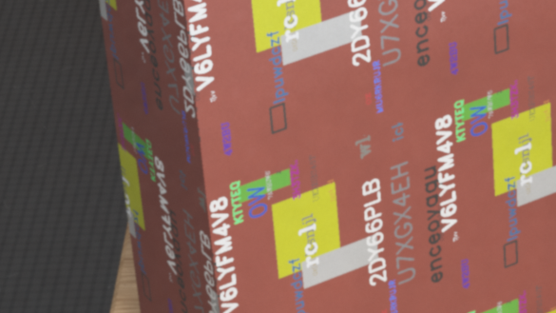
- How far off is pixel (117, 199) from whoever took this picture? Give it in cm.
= 234.9
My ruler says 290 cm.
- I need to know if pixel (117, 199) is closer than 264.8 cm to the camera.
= no
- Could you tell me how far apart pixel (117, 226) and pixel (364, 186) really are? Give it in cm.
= 180.2
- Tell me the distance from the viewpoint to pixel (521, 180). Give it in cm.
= 110.3
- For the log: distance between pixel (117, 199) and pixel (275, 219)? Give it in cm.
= 186.2
